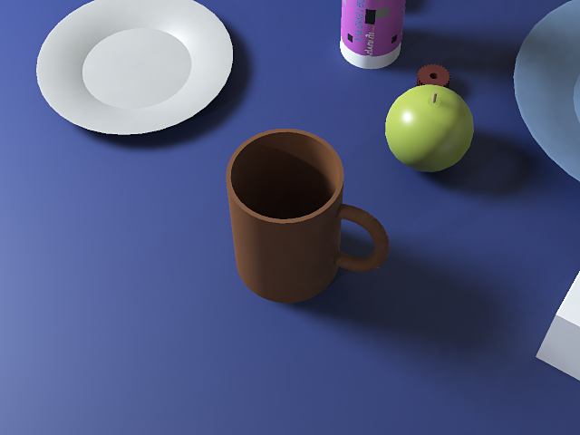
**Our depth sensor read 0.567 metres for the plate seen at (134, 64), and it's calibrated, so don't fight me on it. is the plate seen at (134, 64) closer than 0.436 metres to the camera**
No.

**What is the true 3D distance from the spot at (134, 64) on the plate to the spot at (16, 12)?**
I get 0.096 metres.

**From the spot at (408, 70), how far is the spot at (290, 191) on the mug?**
I get 0.133 metres.

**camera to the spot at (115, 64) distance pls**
Depth: 0.567 metres.

